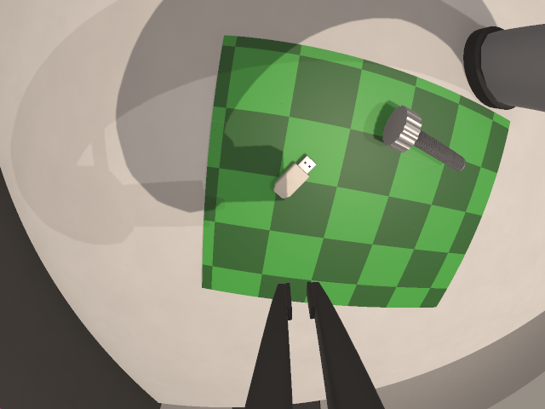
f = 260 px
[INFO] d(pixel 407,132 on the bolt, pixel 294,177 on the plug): 4.1 inches
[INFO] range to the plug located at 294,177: 9 inches
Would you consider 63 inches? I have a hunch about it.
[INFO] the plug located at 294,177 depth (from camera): 9 inches
